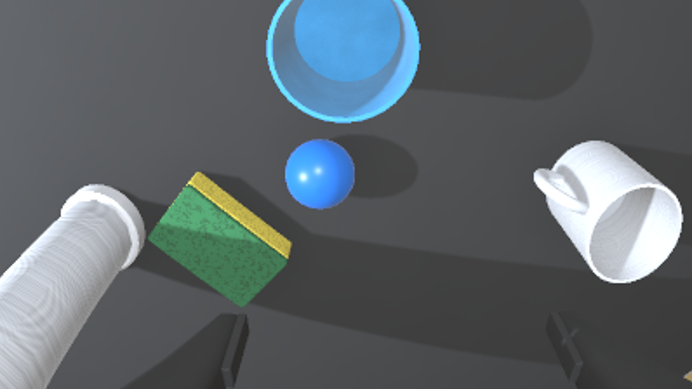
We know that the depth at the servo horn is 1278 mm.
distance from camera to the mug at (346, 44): 381 mm
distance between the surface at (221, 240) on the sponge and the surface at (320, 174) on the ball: 117 mm
